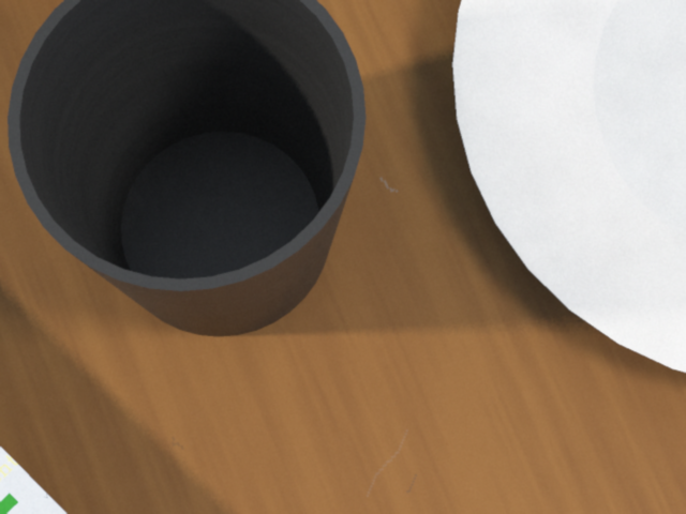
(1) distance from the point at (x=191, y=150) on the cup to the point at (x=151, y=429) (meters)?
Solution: Around 0.08 m
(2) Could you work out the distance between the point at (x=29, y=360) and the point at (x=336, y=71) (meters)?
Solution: Around 0.136 m
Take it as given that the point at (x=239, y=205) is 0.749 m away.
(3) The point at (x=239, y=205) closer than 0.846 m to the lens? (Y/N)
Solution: Y
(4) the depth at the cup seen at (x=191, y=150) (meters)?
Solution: Around 0.754 m
